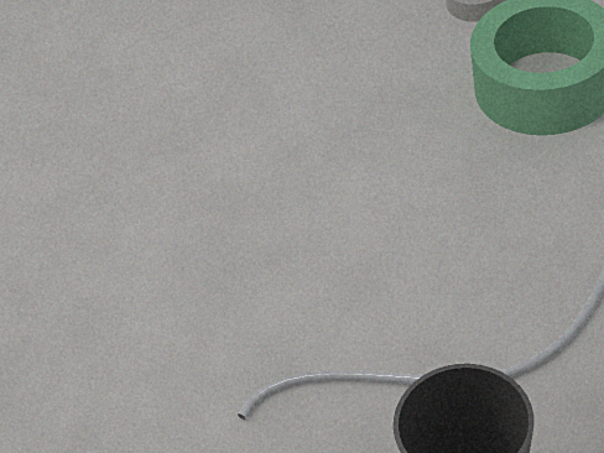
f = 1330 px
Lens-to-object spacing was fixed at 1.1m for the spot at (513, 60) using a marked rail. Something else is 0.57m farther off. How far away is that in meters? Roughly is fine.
1.67
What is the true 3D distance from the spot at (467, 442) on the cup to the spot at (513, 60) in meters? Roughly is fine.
0.39
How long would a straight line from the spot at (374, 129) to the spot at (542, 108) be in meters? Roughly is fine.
0.14
